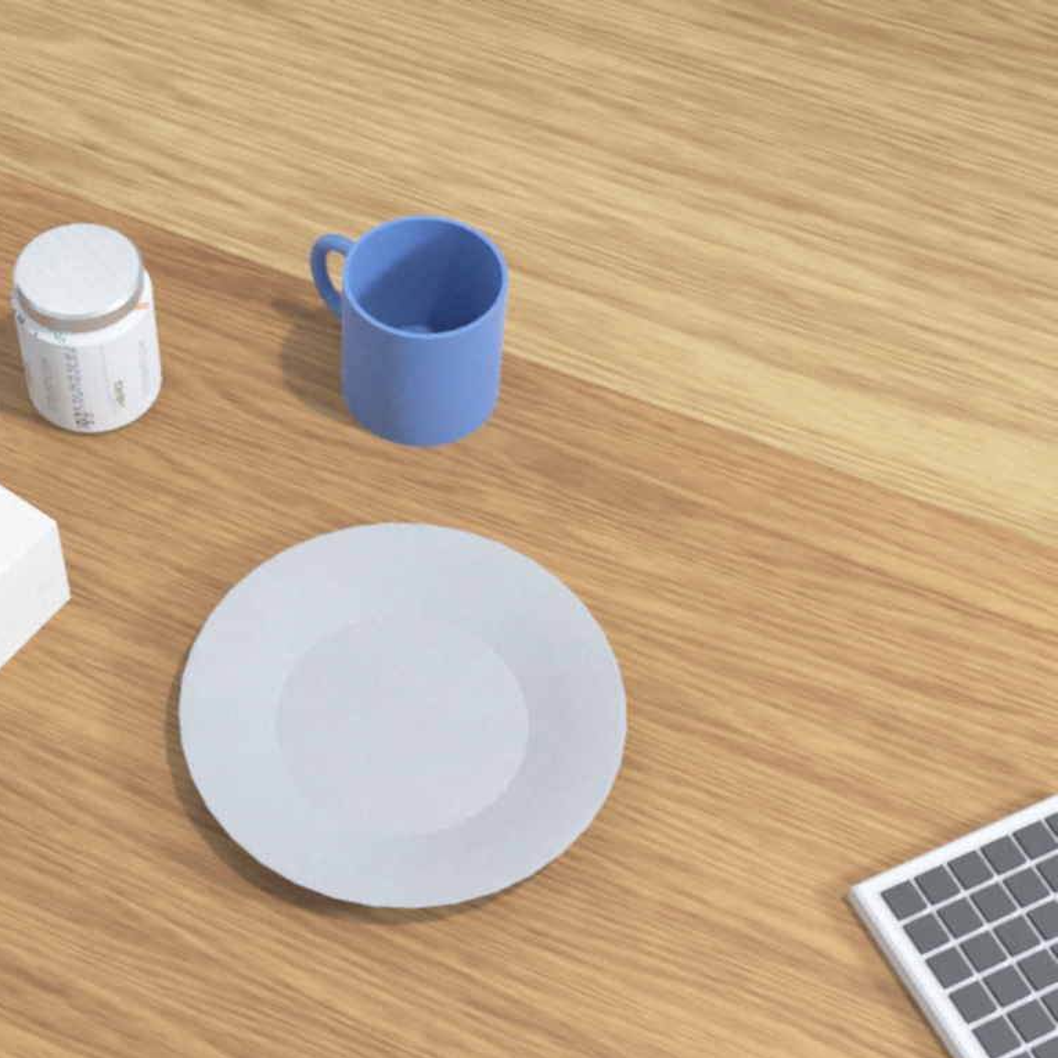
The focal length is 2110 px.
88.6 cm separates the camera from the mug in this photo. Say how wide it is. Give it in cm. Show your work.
Distance from the camera = 88.6 cm (from the question)
Edges: (342, 348), (504, 313)
Size in the image = sqrt((504 - 342)**2 + (348 - 313)**2) = 166 px
True size = distance from the camera * size in the image / focal length = 88.6 * 166 / 2110 = 7.0 cm
